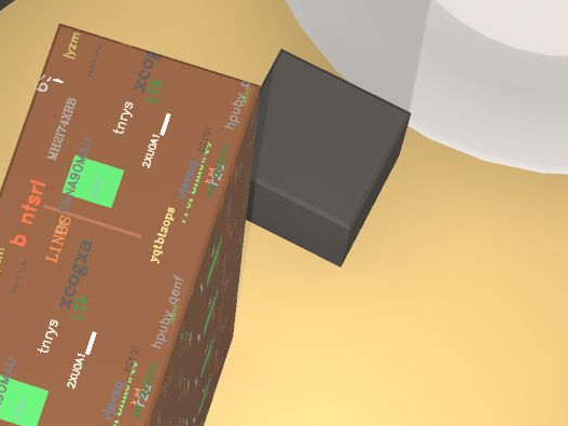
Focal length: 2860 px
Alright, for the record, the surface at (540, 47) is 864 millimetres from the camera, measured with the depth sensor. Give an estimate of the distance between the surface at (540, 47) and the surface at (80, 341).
308 millimetres
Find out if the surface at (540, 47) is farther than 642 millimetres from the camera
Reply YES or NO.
YES
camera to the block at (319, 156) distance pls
809 millimetres
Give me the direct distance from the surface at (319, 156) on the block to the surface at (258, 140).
18 millimetres
